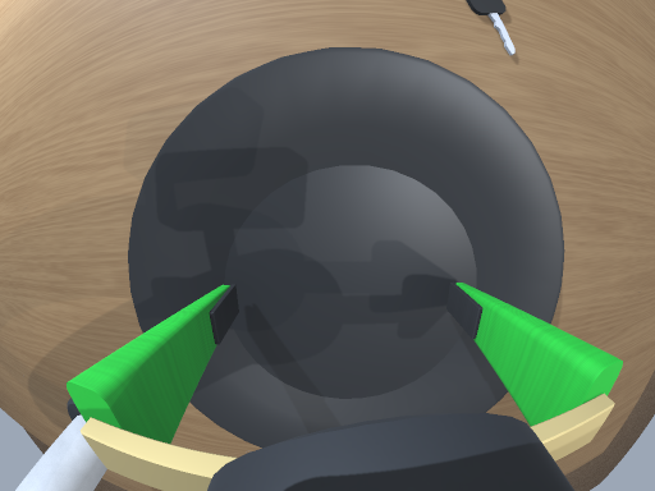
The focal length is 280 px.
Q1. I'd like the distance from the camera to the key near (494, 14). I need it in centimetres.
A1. About 10.1 centimetres from the camera.

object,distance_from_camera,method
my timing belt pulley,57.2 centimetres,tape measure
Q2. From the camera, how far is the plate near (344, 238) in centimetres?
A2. Around 13.3 centimetres.

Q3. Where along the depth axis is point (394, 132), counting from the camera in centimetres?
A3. That's 11.5 centimetres.

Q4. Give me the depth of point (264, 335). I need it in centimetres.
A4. 14.7 centimetres or so.

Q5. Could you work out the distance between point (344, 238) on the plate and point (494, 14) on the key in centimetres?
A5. Close to 15.7 centimetres.

